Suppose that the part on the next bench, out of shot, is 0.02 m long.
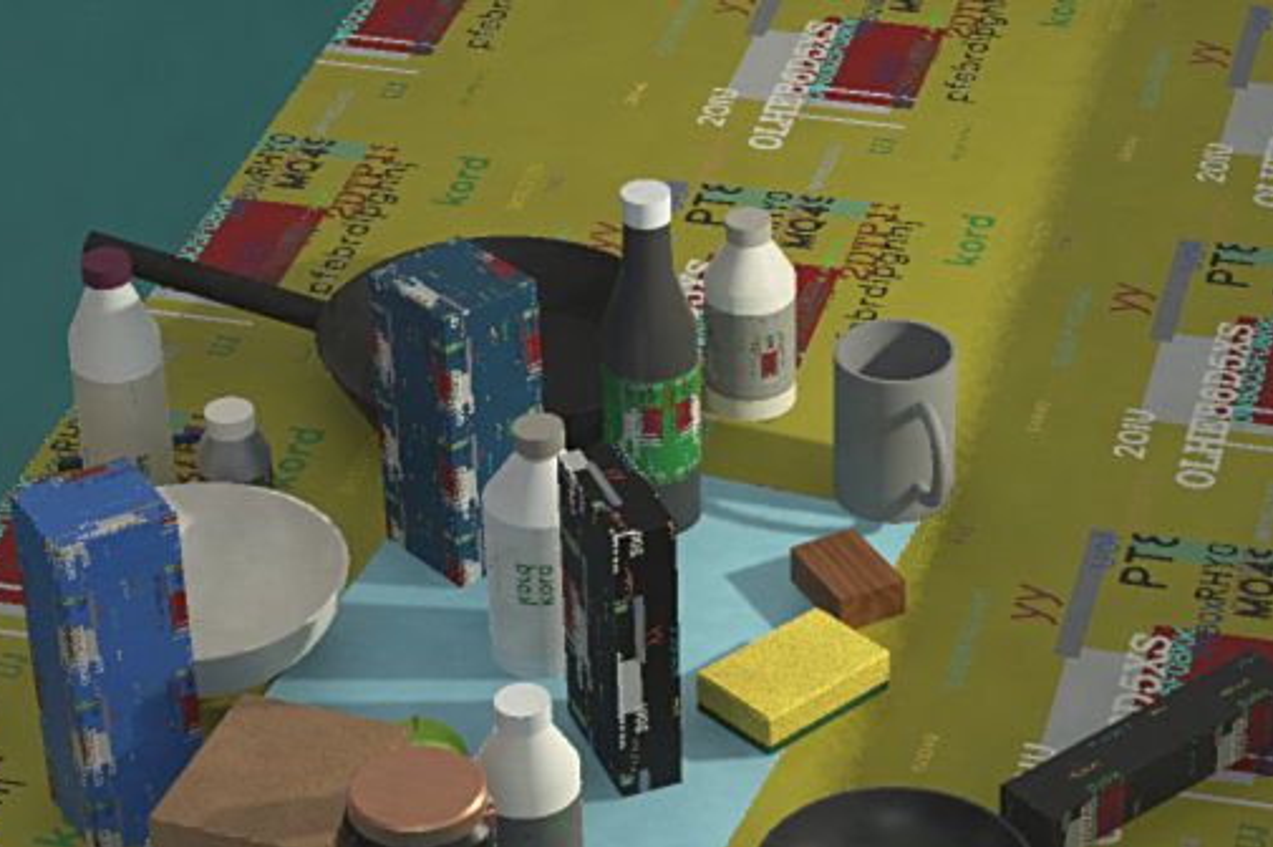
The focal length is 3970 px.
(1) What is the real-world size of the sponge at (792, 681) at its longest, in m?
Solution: 0.1
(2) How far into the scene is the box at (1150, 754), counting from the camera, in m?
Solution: 2.26
